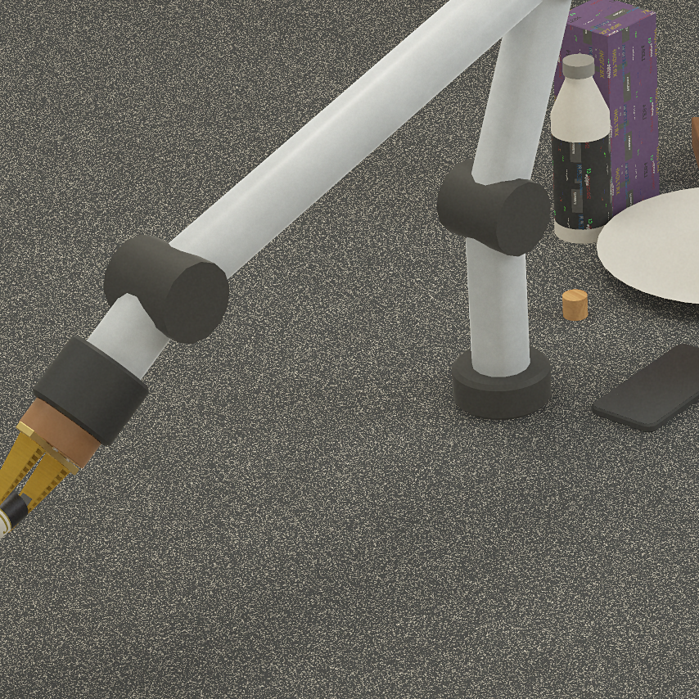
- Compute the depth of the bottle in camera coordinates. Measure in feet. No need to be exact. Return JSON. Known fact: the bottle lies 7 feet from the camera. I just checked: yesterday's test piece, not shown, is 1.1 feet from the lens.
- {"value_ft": 7}
